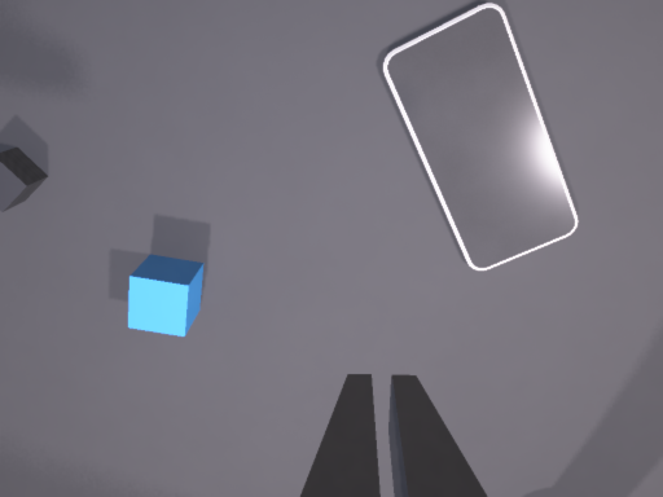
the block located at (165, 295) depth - 0.326 meters.
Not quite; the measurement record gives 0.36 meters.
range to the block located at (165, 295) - 0.36 meters.
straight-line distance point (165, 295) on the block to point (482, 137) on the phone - 0.226 meters.
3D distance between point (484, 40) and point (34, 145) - 0.295 meters.
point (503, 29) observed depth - 0.321 meters.
